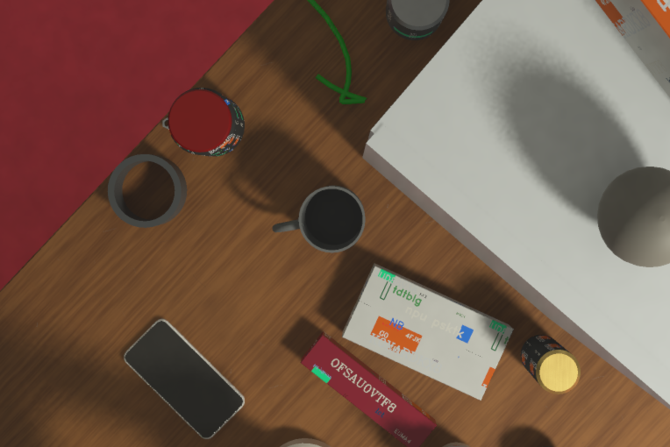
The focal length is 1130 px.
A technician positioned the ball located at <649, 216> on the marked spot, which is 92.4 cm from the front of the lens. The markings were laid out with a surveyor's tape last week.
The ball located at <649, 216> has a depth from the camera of 92.4 cm.
